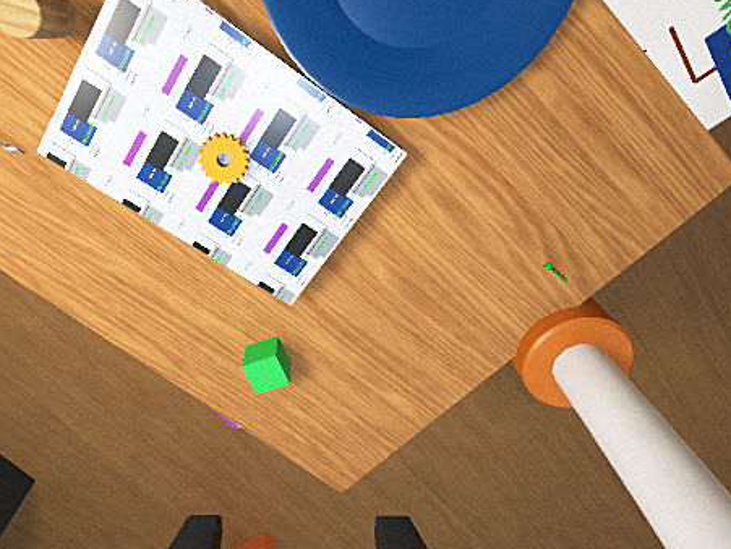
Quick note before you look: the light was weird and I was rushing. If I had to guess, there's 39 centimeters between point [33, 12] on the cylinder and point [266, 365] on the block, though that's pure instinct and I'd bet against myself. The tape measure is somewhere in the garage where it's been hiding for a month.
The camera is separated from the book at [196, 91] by 32 centimeters.
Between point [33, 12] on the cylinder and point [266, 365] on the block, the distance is 28 centimeters.
